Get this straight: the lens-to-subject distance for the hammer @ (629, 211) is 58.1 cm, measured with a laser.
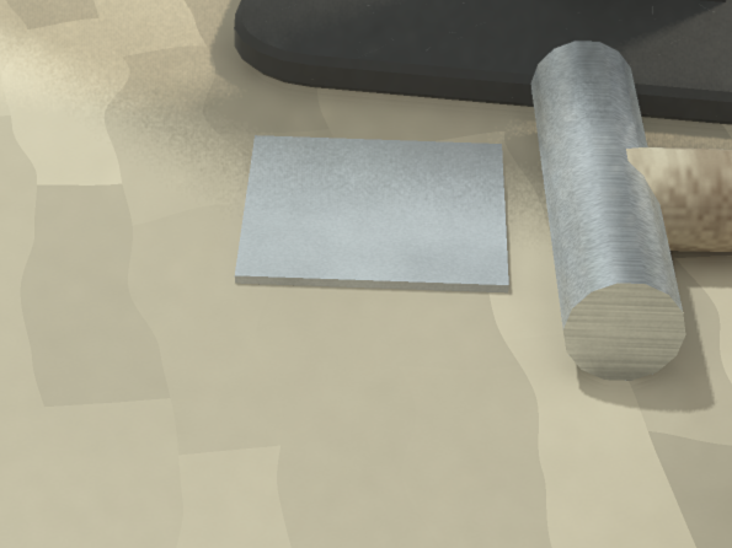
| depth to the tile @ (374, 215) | 63.2 cm |
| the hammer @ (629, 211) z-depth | 58.1 cm |
